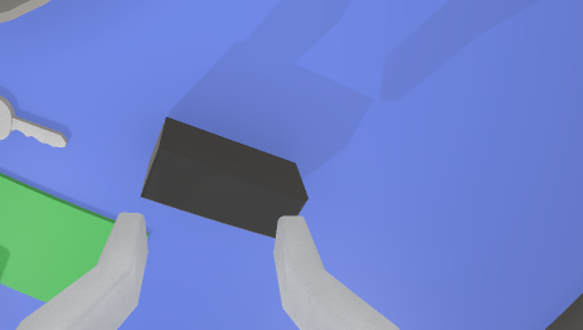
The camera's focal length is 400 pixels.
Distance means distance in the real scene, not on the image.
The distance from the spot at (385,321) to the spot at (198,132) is 10 cm.
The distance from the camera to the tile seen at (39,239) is 18 cm.
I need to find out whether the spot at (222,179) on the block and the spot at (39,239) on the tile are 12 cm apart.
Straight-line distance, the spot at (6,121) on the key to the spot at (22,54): 3 cm.
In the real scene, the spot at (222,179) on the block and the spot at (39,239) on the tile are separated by 11 cm, point to point.
